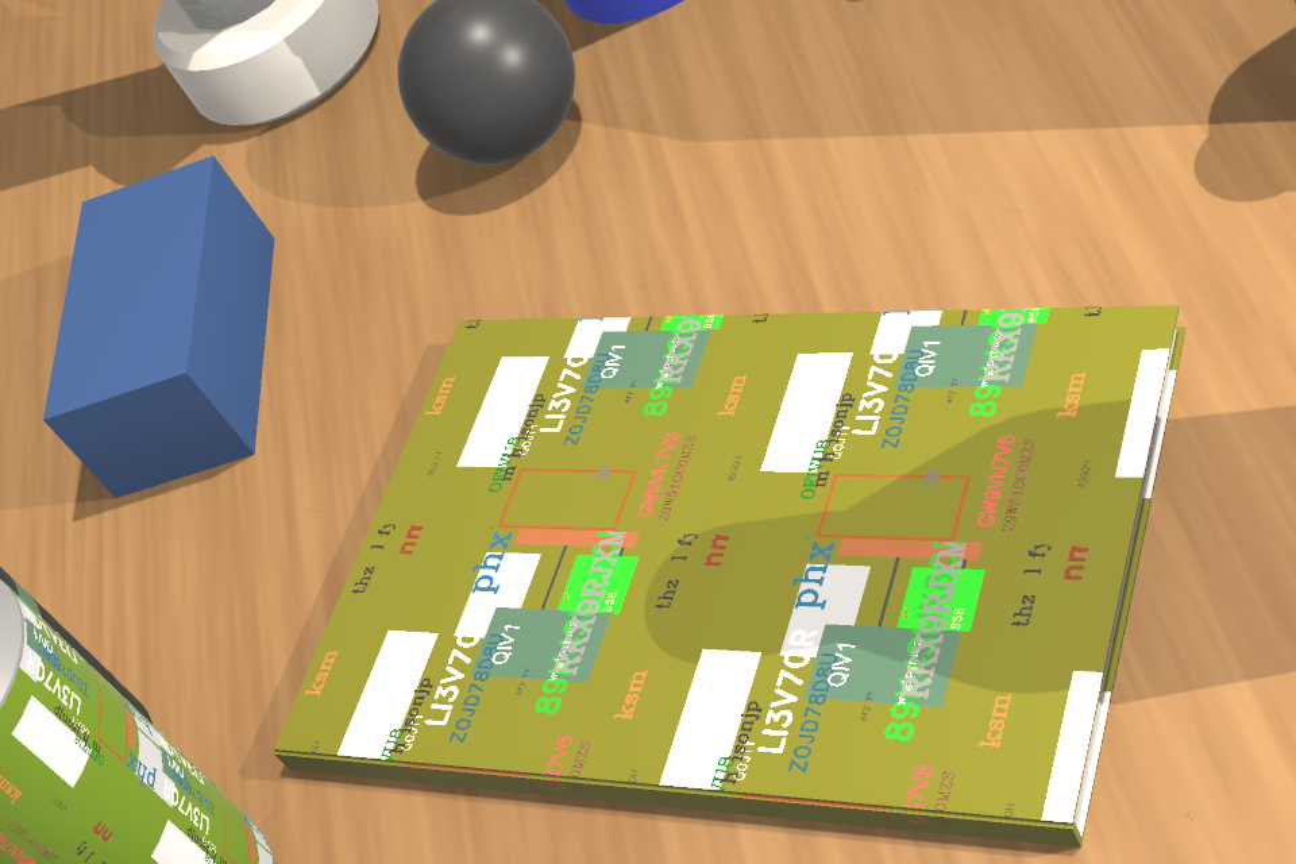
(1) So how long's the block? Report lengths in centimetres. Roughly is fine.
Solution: Looks like 11 cm.
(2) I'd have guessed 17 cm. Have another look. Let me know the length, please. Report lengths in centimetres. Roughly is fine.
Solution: 11 cm or so.
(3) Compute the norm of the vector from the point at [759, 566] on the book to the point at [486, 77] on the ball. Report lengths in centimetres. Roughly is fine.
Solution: Estimated: 20 cm.
